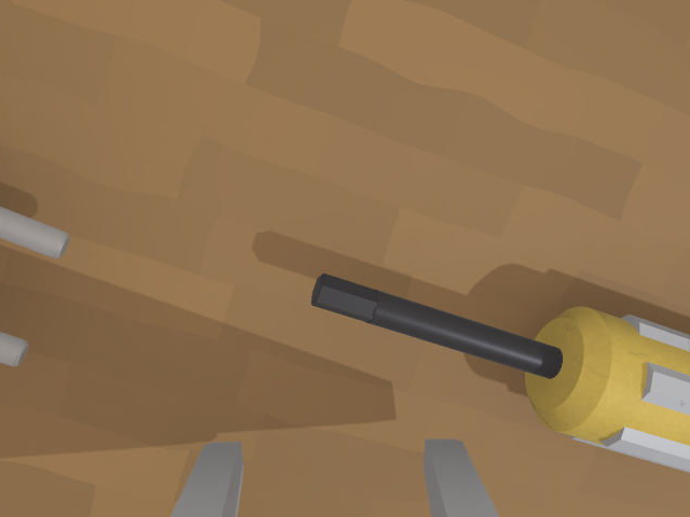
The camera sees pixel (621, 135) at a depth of 4.5 inches.
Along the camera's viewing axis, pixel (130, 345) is 4.3 inches out.
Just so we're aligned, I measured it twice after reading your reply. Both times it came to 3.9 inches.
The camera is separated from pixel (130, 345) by 3.9 inches.
